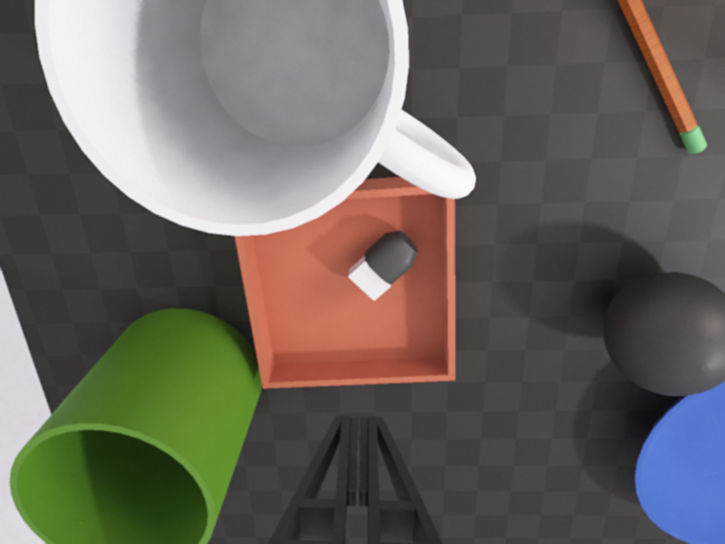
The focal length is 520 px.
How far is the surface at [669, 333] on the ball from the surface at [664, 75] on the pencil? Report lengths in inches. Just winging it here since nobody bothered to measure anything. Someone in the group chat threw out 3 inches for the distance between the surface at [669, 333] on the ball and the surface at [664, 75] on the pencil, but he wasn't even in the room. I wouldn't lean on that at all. 4 inches.
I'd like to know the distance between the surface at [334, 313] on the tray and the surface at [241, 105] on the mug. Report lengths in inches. 4 inches.
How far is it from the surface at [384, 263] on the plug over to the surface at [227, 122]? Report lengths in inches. 4 inches.
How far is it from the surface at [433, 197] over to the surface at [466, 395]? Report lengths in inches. 5 inches.
